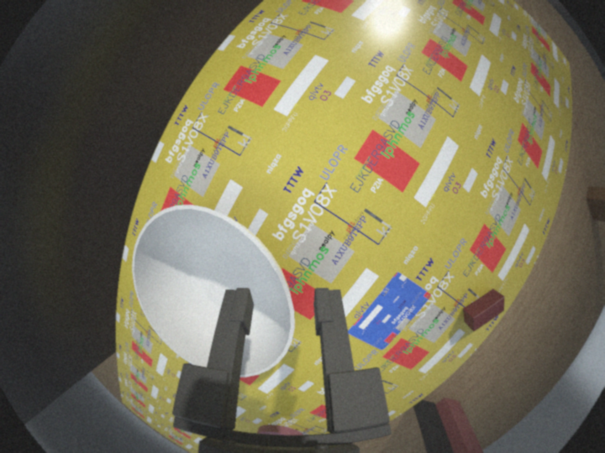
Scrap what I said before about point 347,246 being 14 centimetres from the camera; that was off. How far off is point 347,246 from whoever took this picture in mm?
195 millimeters or so.
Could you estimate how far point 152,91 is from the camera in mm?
It's 274 millimeters away.
